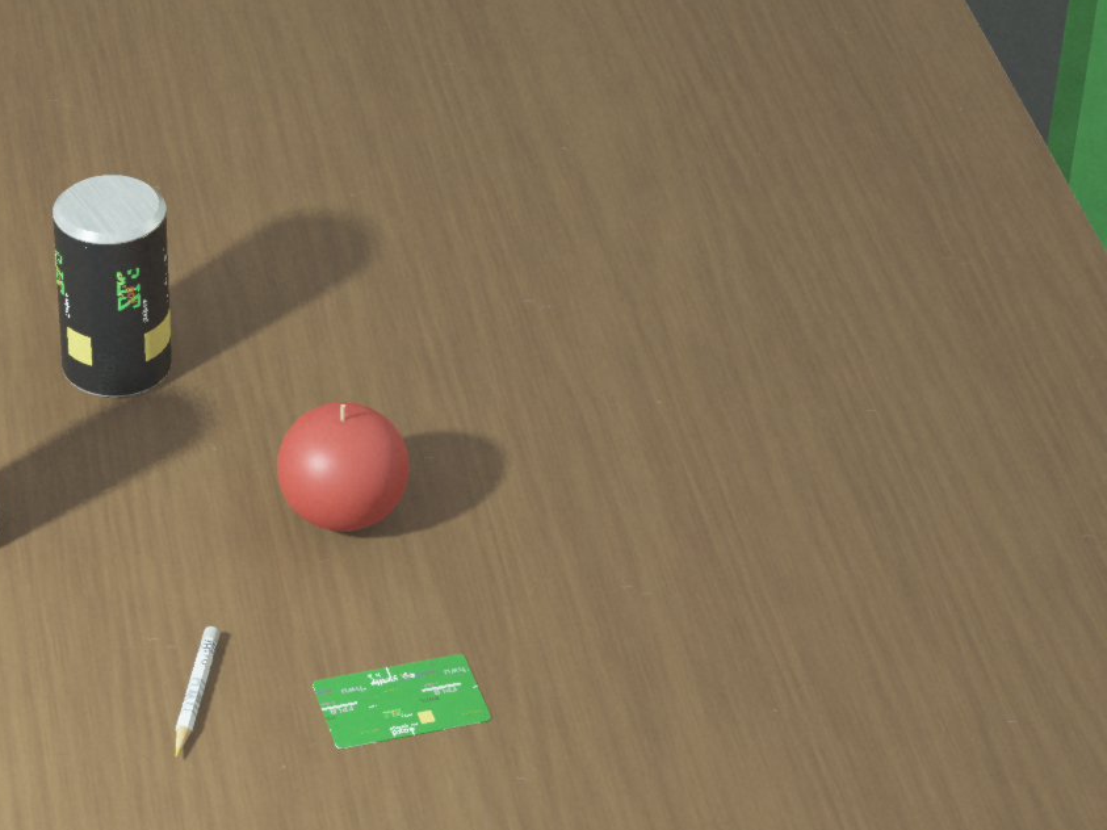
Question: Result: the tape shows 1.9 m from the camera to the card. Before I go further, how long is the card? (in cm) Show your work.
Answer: Distance ≈ 190.0 cm (as stated)
Endpoints: (325, 715), (477, 687)
Apparent span = √((477 - 325)² + (715 - 687)²) = 155 px
Focal length ≈ 3590 px
Real span = distance × apparent span / focal length = 190.0 × 155 / 3590 = 8.2 cm
